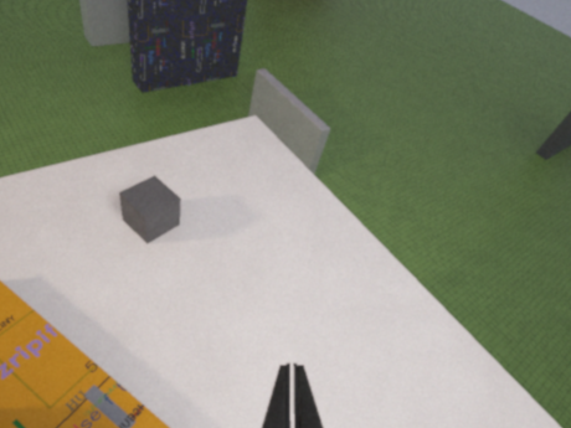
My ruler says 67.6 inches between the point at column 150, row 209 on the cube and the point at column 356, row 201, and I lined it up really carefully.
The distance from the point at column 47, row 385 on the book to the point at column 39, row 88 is 90.6 inches.
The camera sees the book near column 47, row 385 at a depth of 16.2 inches.
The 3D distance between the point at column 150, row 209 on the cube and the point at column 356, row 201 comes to 67.6 inches.
